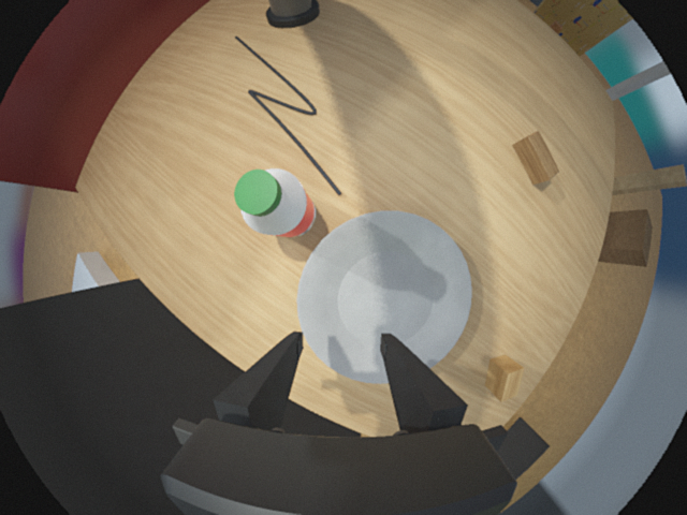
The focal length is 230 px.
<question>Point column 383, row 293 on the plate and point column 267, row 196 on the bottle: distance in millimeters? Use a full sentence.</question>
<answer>The Euclidean distance from point column 383, row 293 on the plate to point column 267, row 196 on the bottle measures 173 millimetres.</answer>
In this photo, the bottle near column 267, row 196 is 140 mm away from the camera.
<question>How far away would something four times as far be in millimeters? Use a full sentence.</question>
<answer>That would be 560 millimetres.</answer>
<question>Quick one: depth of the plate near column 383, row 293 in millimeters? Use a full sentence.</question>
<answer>The depth of the plate near column 383, row 293 is 264 millimetres.</answer>
